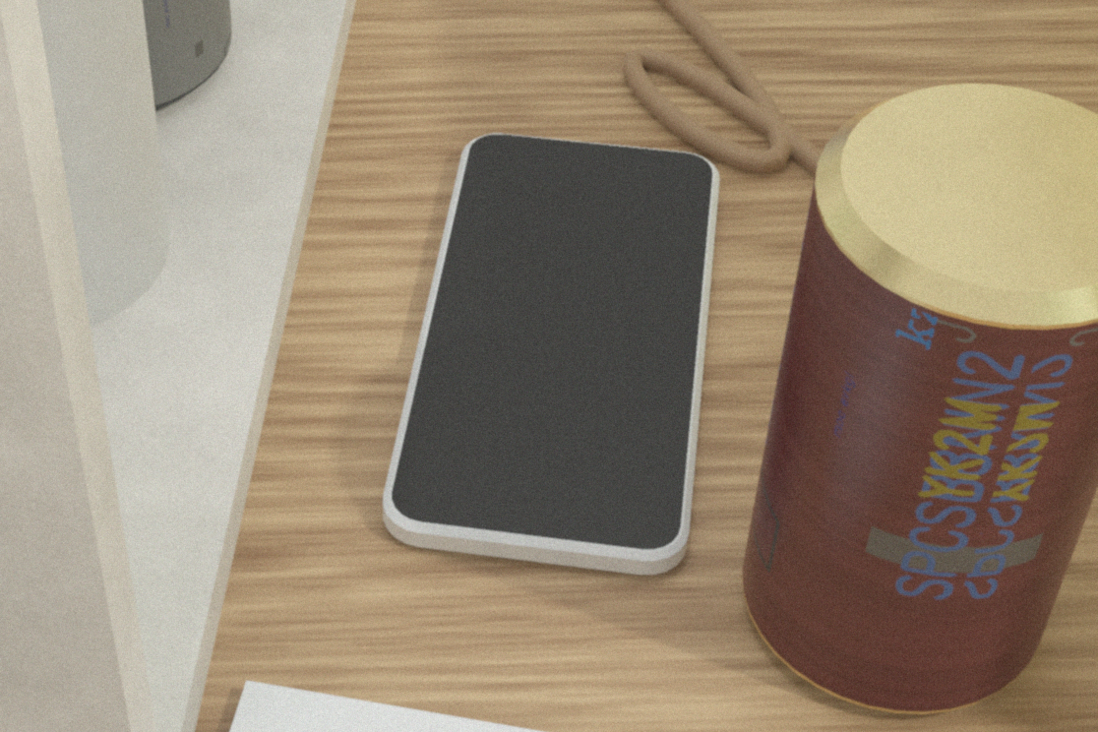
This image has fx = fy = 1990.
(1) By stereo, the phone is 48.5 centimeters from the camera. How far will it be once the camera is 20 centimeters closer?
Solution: 28.5 centimeters
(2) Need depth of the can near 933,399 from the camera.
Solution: Roughly 35.3 centimeters
